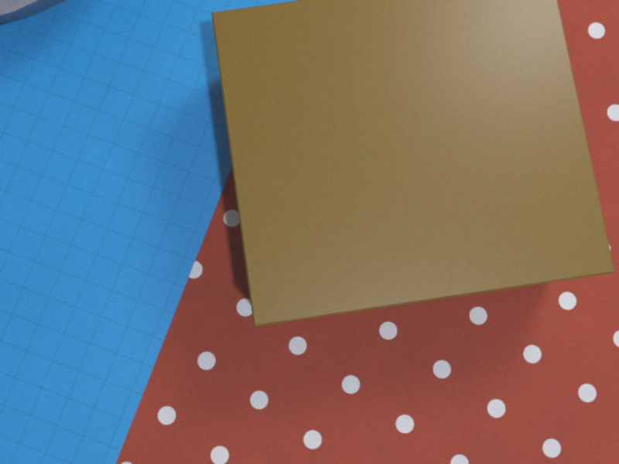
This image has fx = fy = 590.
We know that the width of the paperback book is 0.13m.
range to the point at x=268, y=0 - 0.34m.
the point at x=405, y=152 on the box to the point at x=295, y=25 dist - 0.076m.
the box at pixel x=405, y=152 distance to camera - 0.26m.
